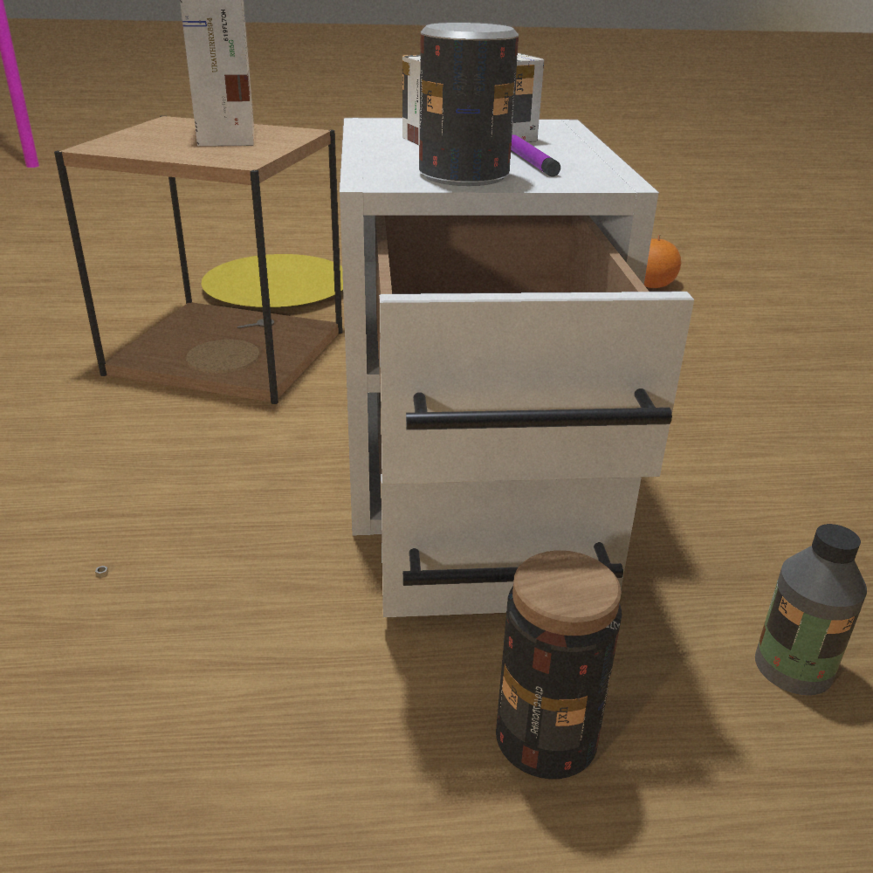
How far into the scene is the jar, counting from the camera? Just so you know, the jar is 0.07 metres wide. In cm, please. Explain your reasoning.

Actual span ≈ 7.0 cm (given)
Edges: (502, 659), (611, 669)
Span in pixels = √((611 − 502)² + (669 − 659)²) = 109 px
Focal length ≈ 840 px
Distance from the camera = focal length × actual span / span in pixels = 840 × 7.0 / 109 = 53.9 cm
